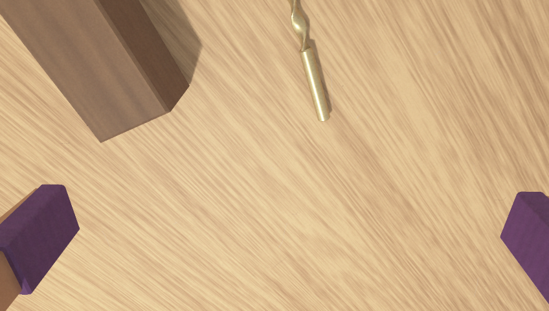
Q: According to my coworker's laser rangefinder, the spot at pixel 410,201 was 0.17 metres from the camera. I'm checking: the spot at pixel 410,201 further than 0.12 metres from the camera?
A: yes
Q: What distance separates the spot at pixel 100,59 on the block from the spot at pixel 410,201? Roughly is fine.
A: 0.14 metres
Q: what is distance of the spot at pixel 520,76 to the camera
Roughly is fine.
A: 0.14 metres
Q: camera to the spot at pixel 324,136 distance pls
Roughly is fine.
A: 0.16 metres
